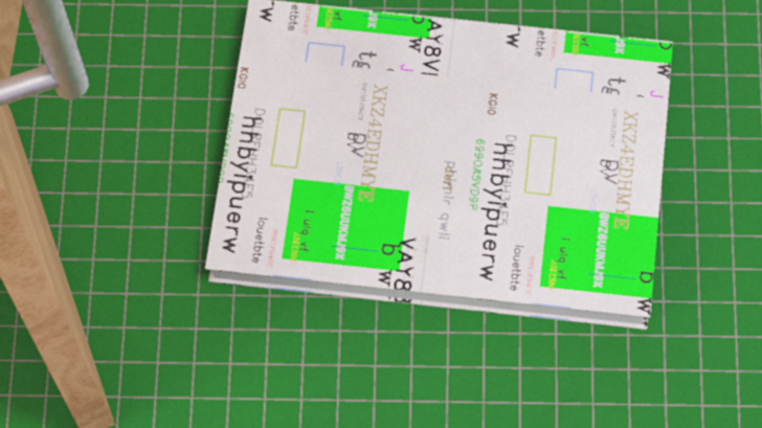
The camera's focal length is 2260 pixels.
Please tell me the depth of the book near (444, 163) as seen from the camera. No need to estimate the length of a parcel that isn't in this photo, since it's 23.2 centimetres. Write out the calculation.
Physical size ≈ 19.0 cm
Edges: (226, 139), (659, 185)
Apparent size = √((659 − 226)² + (185 − 139)²) = 435 px
Depth = focal length × physical size ÷ apparent size = 2260 × 19.0 ÷ 435 = 98.7 cm
